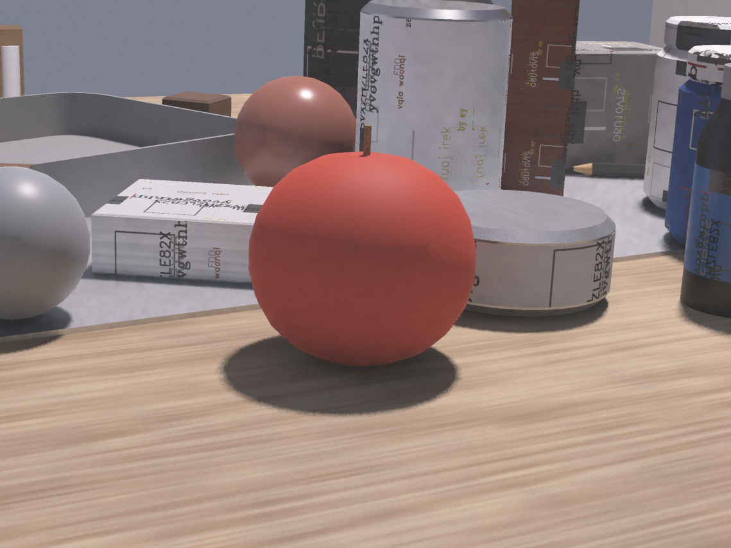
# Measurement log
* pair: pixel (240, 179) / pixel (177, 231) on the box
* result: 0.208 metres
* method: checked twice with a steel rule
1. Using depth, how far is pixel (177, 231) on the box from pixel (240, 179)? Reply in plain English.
The direct distance between pixel (177, 231) on the box and pixel (240, 179) works out to 0.208 metres.
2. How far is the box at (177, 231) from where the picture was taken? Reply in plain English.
The distance from the camera to the box at (177, 231) is 0.593 metres.
